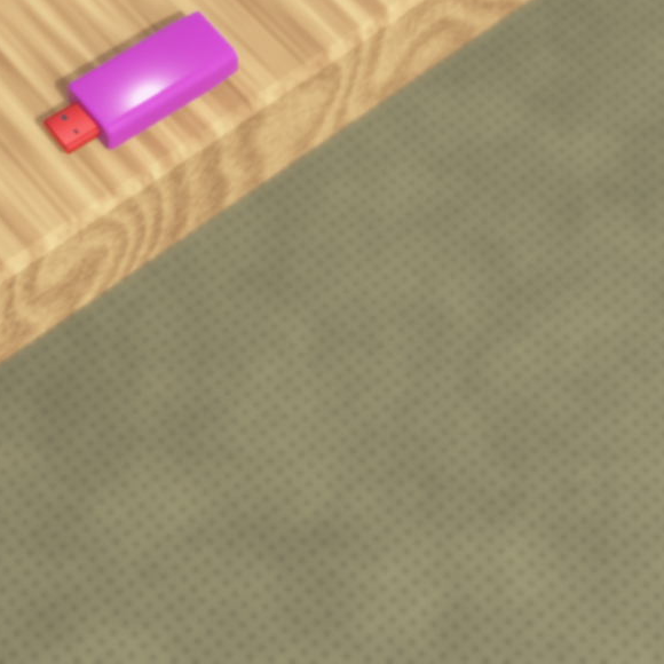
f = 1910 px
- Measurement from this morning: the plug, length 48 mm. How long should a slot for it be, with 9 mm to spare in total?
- 57 mm
